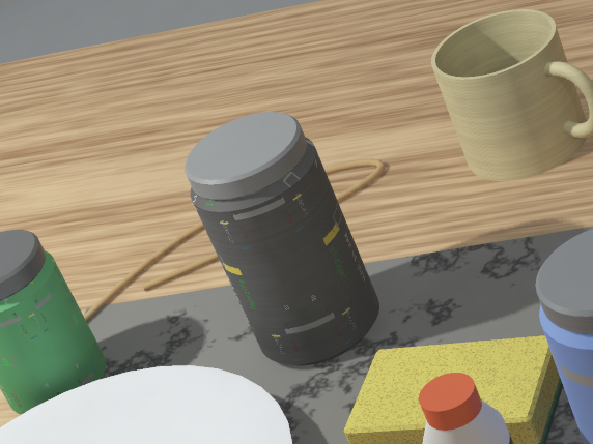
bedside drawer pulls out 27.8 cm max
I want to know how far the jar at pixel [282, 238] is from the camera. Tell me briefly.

The camera sees the jar at pixel [282, 238] at a depth of 111.4 cm.

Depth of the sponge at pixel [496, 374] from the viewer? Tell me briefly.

Measured from the camera, the sponge at pixel [496, 374] is 105 cm away.

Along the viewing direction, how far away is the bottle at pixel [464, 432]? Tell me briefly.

The bottle at pixel [464, 432] sits 93.6 cm from the camera.

